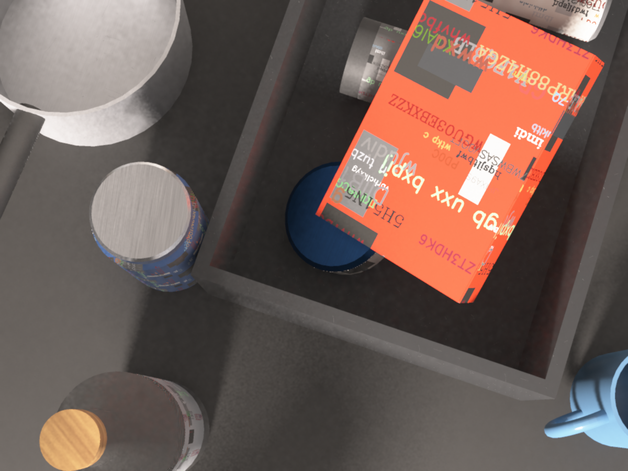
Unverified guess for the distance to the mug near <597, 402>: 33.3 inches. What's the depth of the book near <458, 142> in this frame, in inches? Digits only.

28

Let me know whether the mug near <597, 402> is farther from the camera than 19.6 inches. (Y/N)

Y

